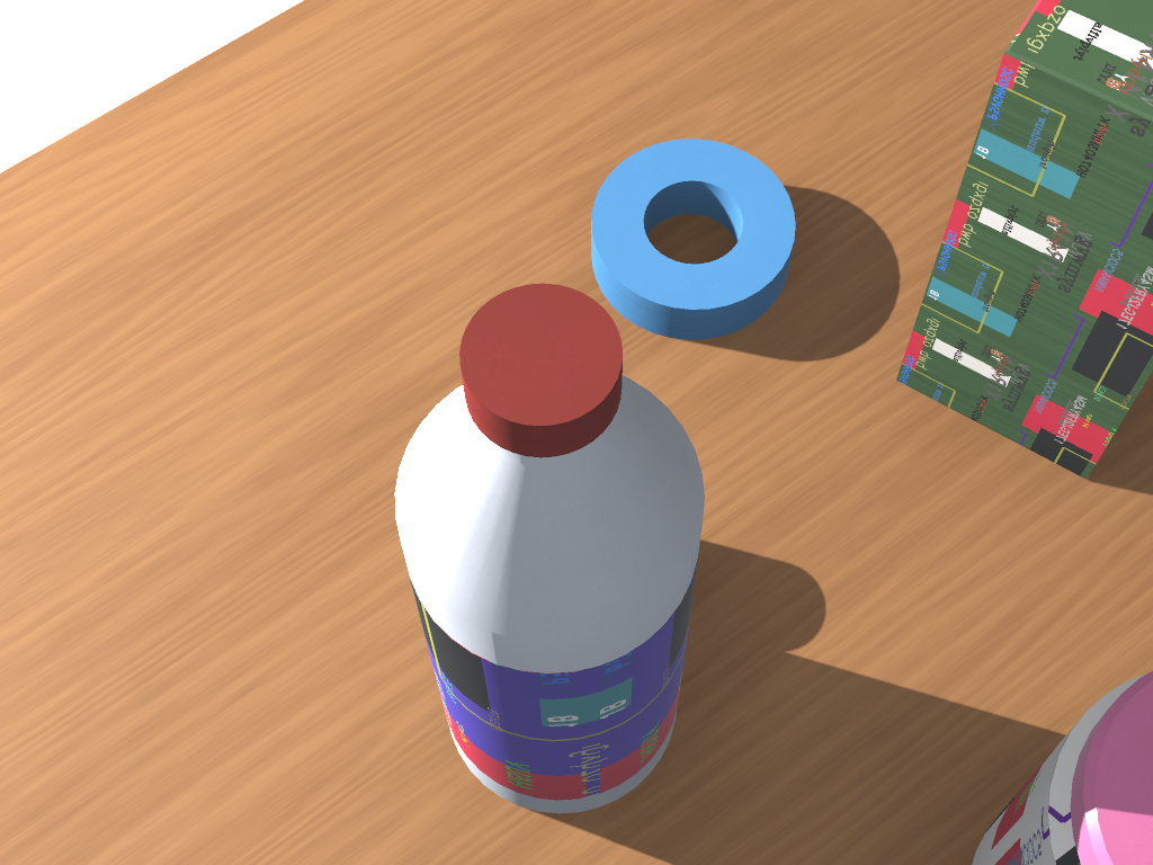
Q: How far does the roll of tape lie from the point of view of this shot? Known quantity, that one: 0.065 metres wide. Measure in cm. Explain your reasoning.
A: True size ≈ 6.5 cm (as stated)
Endpoints: (591, 239), (794, 239)
Size in the image = 794 − 591 = 203 px
Focal length ≈ 1700 px
Depth = focal length × true size ÷ size in the image = 1700 × 6.5 ÷ 203 = 54.4 cm
